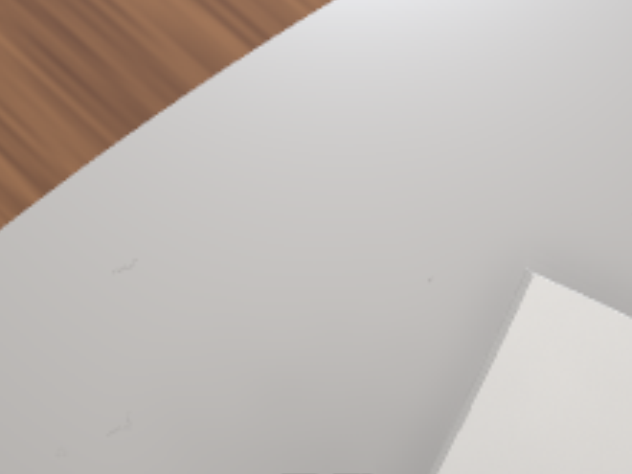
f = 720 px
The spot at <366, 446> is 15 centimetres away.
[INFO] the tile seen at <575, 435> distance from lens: 14.2 centimetres
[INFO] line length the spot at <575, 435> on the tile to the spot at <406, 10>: 9.5 centimetres
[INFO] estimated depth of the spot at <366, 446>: 15 centimetres
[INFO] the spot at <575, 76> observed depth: 14 centimetres
